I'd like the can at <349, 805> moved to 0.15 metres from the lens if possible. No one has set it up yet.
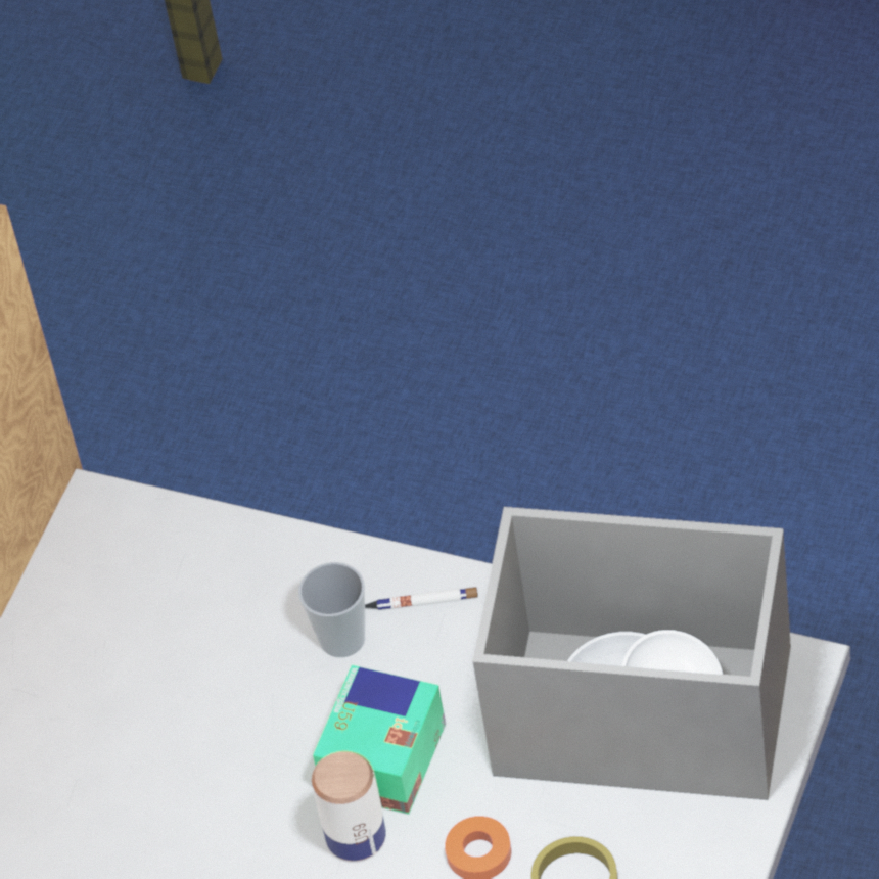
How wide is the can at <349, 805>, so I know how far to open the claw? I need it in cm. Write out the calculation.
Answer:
Depth ≈ 426.0 cm
Opposite edges: (319, 812), (380, 799)
Size in the image = sqrt((380 - 319)^2 + (812 - 799)^2) = 62 px
Focal length ≈ 4060 px
Real size = depth * size in the image / focal length = 426.0 * 62 / 4060 = 6.5 cm
